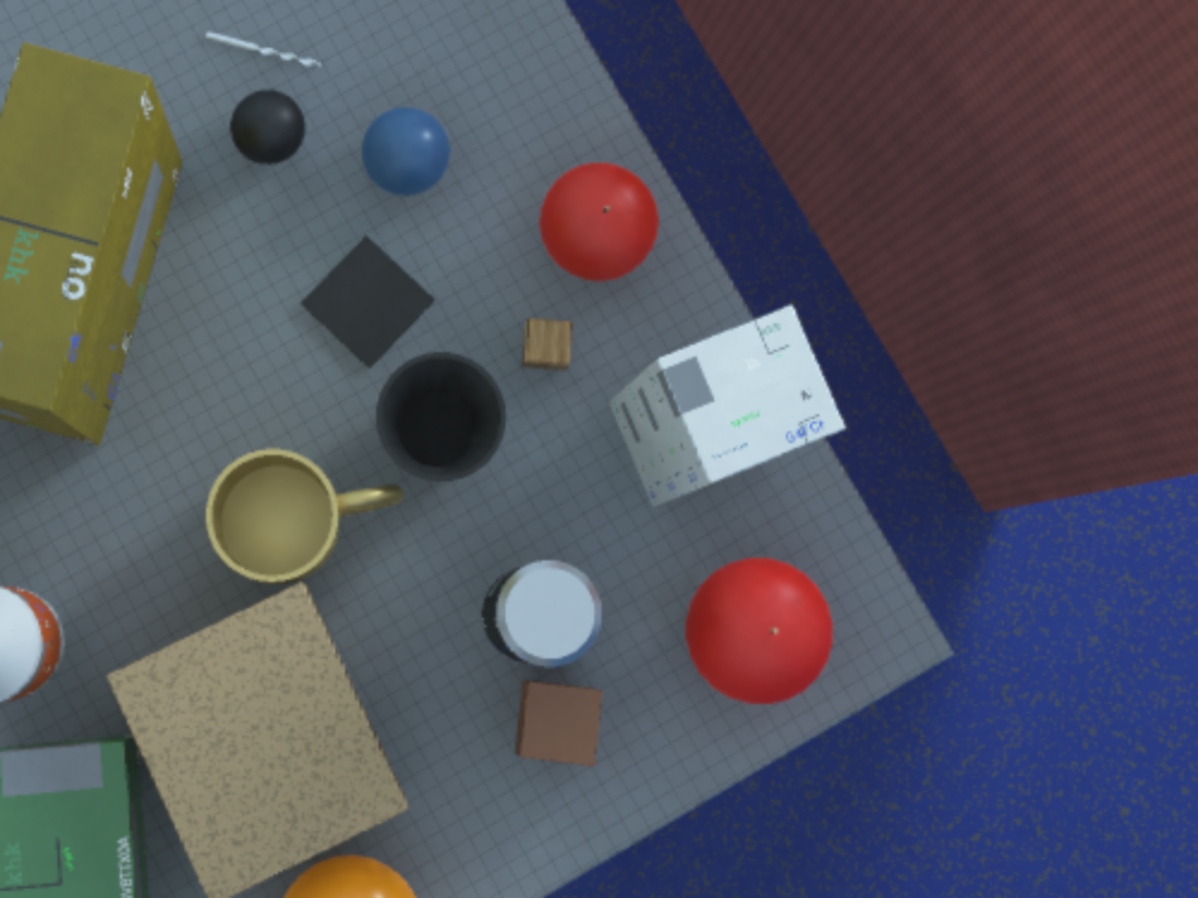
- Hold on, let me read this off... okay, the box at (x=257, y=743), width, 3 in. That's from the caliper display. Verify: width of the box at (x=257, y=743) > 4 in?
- Nope
